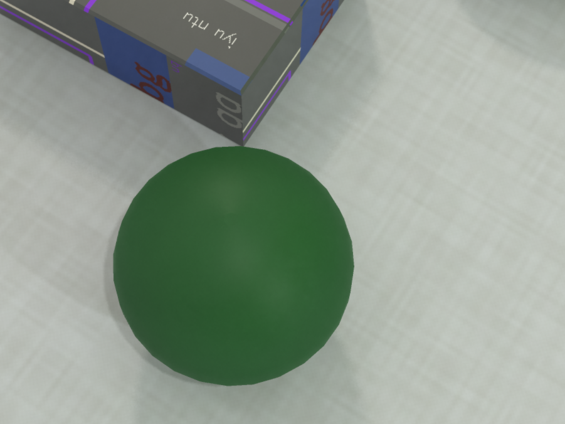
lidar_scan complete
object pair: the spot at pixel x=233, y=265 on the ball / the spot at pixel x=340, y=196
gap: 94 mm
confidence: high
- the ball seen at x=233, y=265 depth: 309 mm
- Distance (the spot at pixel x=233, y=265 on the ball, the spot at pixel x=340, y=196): 94 mm
